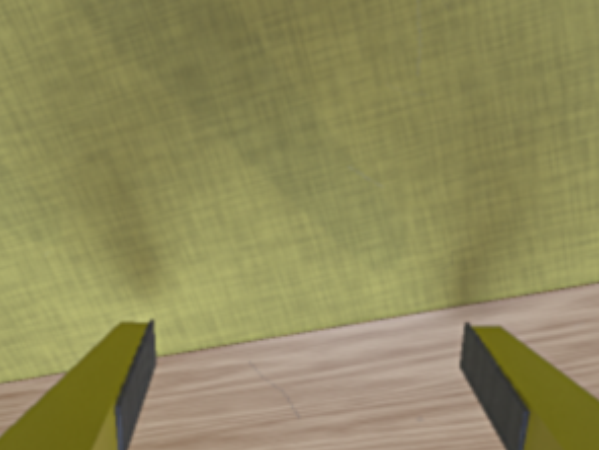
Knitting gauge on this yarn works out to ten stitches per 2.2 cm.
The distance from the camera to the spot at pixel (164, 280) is 16 cm.
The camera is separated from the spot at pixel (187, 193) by 15 cm.
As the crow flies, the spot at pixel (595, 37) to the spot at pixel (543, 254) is 5.1 cm.
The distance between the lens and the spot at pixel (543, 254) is 15.6 cm.
